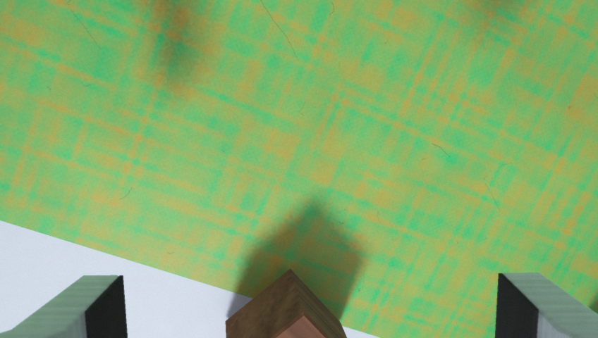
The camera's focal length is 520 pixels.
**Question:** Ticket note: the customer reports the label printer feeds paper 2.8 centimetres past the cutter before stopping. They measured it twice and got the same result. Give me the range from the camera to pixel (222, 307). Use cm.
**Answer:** 19.5 centimeters

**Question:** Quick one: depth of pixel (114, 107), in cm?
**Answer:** 16.9 centimeters

